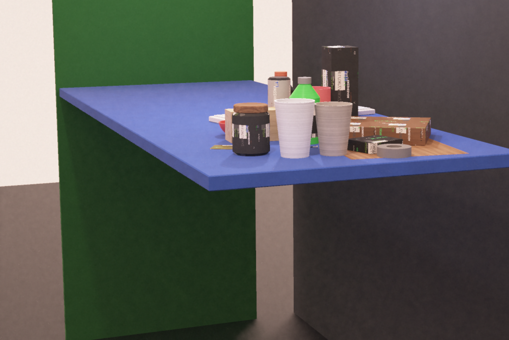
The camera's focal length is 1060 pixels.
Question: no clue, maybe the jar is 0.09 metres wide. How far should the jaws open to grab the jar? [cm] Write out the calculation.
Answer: Depth: about 218.3 cm
Opposite edges: (232, 129), (269, 129)
Size in the image = 269 - 232 = 37 px
Actual size = depth * size in the image / focal length = 218.3 * 37 / 1060 = 7.6 cm
